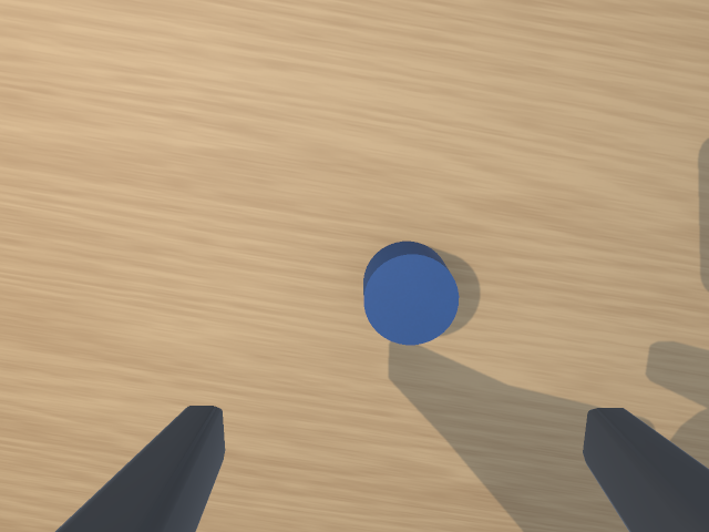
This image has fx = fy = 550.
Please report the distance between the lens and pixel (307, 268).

0.21 m

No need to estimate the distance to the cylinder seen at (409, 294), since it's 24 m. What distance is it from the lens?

It looks closer to 0.19 m, so I'd double-check that 24 m.

